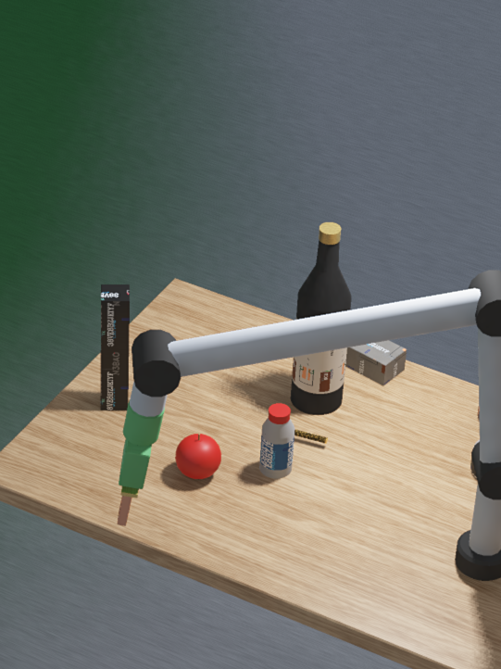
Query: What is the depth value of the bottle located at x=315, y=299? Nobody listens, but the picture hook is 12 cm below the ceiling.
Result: about 310 cm
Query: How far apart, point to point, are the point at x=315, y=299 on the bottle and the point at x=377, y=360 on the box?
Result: about 20 cm
